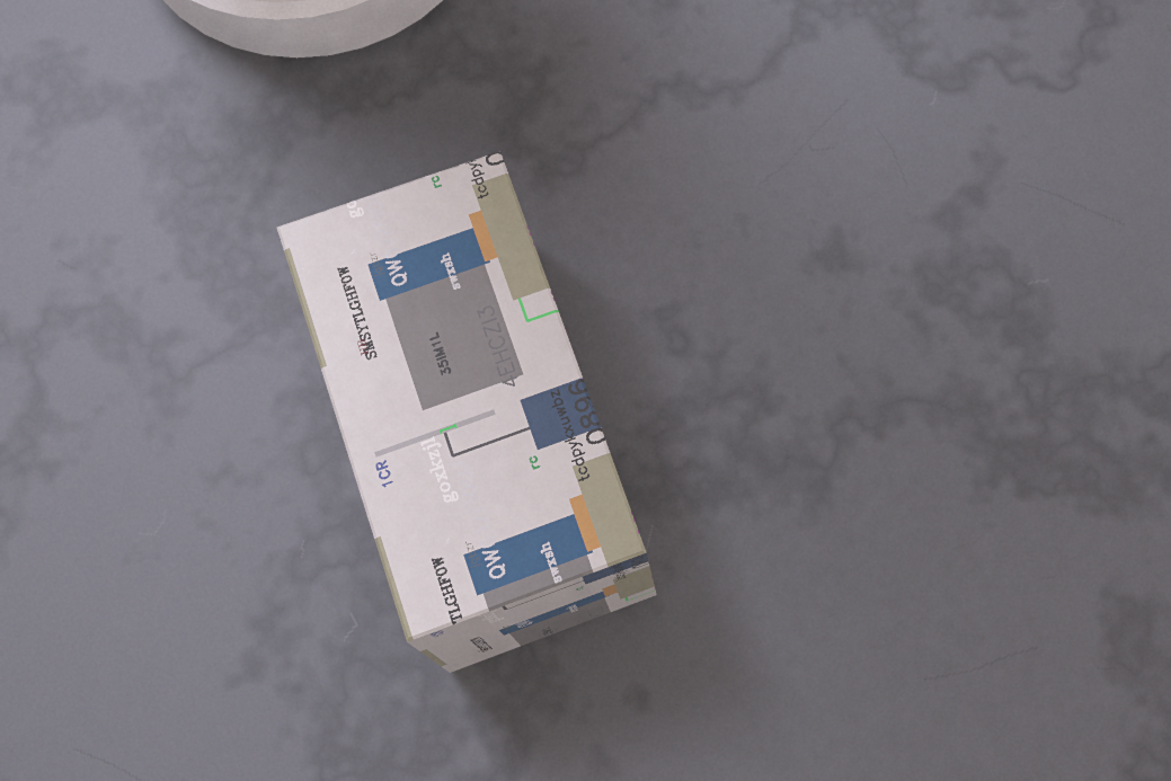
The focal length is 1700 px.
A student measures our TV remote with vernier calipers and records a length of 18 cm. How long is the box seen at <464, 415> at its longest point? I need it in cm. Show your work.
Distance from the camera: about 48.7 cm
Edge pixels: (387, 189), (540, 638)
Span in the image = sqrt((540 - 387)^2 + (638 - 189)^2) = 474 px
Physical span = distance from the camera * span in the image / focal length = 48.7 * 474 / 1700 = 13.6 cm
